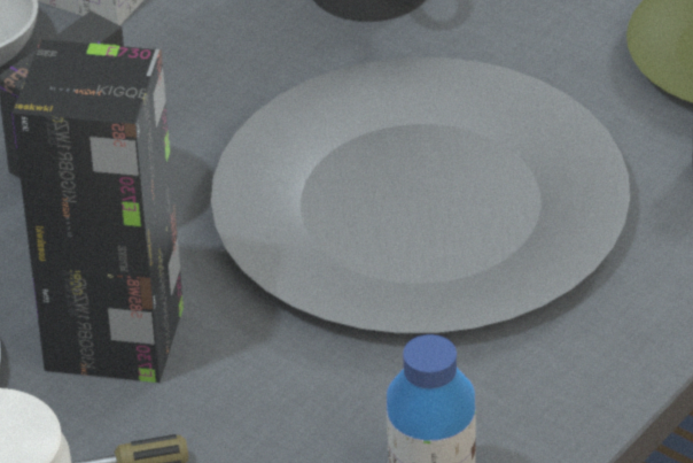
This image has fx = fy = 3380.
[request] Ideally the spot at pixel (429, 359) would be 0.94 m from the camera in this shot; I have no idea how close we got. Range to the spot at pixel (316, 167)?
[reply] 2.18 m
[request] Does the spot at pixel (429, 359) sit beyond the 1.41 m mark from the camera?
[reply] yes
